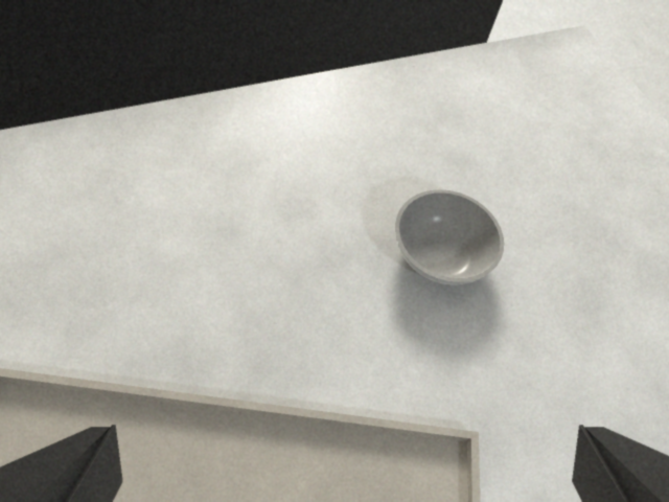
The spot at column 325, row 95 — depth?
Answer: approximately 0.559 m
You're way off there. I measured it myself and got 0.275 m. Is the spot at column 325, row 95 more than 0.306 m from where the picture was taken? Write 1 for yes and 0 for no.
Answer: 0
